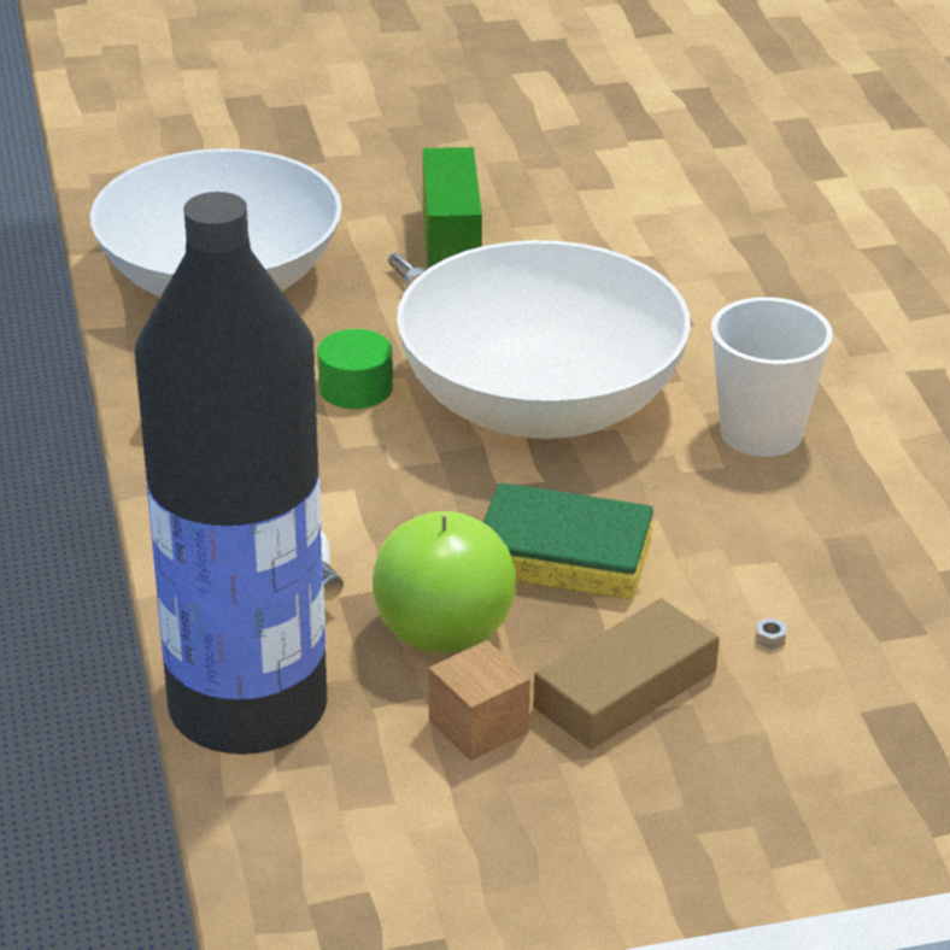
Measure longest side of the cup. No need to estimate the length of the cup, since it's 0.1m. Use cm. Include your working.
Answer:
True size ≈ 10.0 cm (your figure)
So the length is 10.0 cm.
